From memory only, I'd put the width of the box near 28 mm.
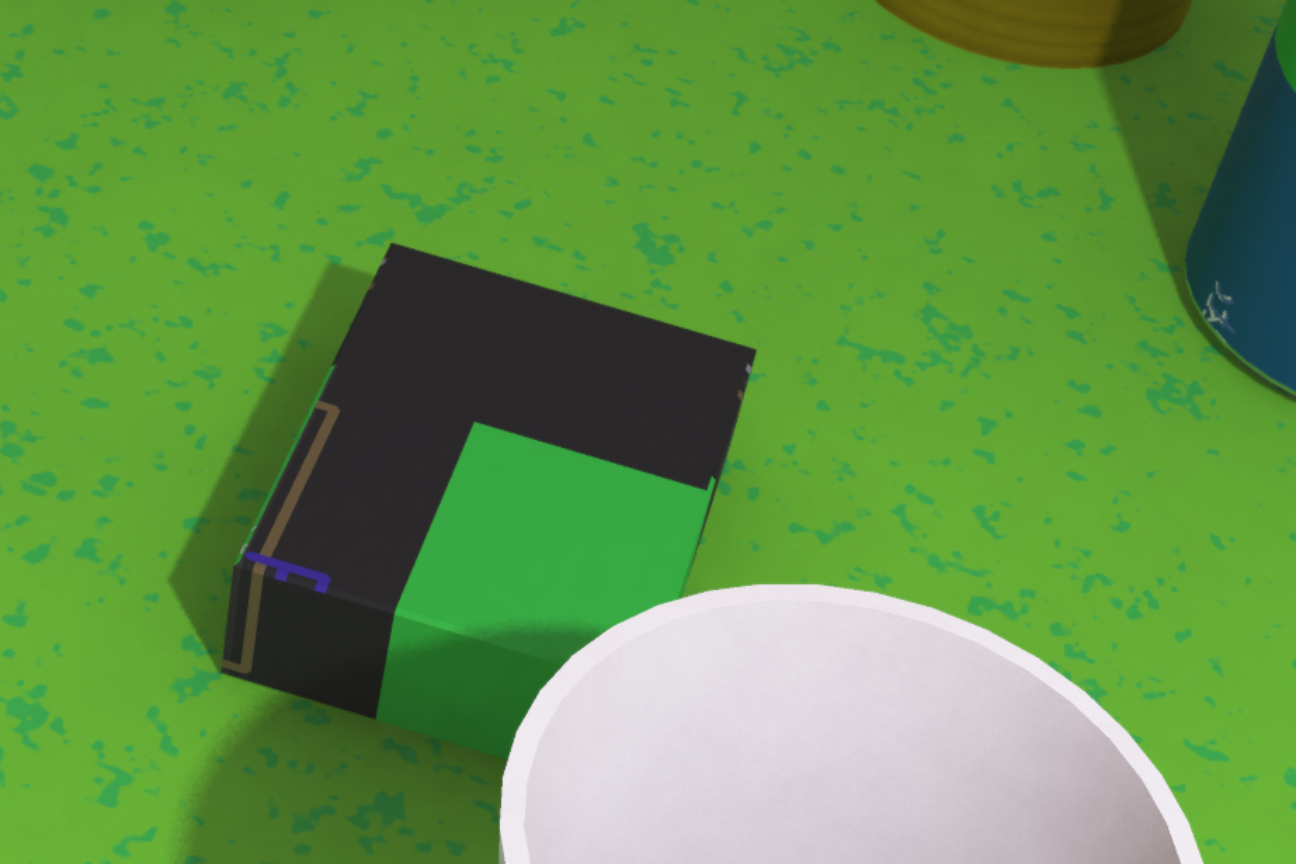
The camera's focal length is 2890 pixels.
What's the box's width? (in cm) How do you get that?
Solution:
Depth: about 48.5 cm
Edge pixels: (289, 450), (689, 572)
Apparent size = sqrt((689 - 289)^2 + (572 - 450)^2) = 418 px
True size = depth * apparent size / focal length = 48.5 * 418 / 2890 = 7.0 cm
